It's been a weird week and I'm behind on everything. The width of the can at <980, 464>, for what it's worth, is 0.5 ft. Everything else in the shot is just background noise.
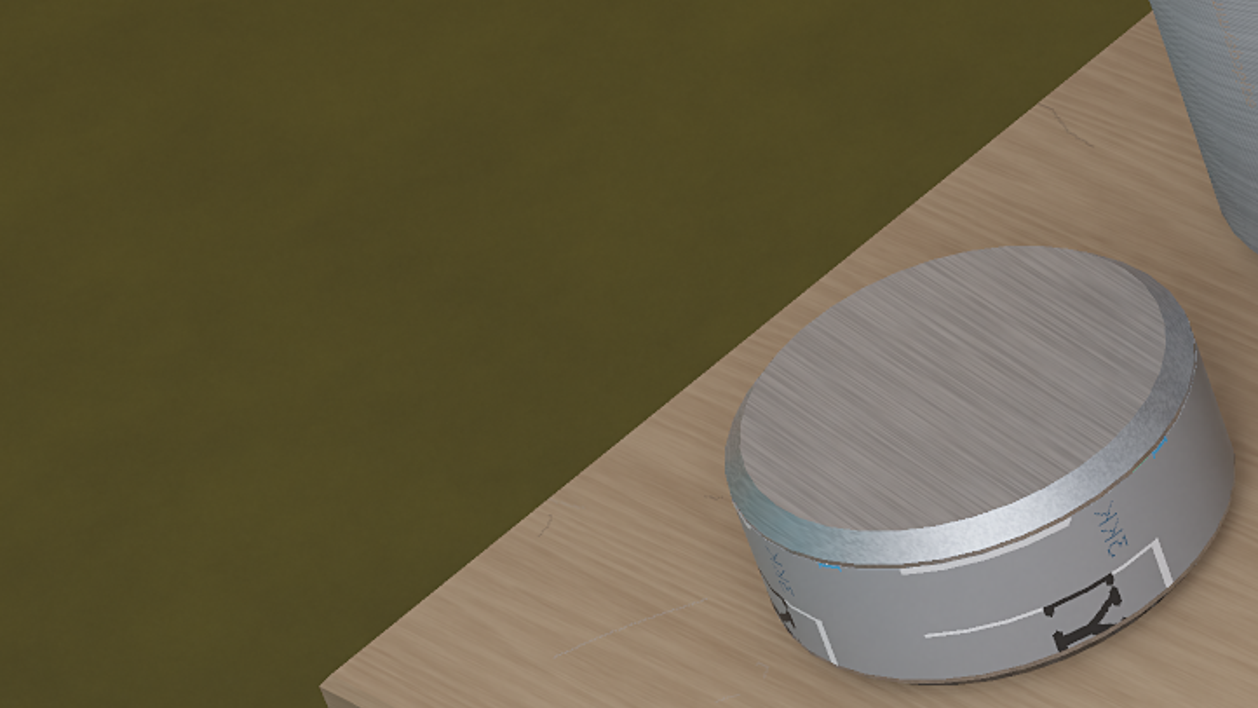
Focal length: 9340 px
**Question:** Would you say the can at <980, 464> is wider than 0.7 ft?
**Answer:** No.

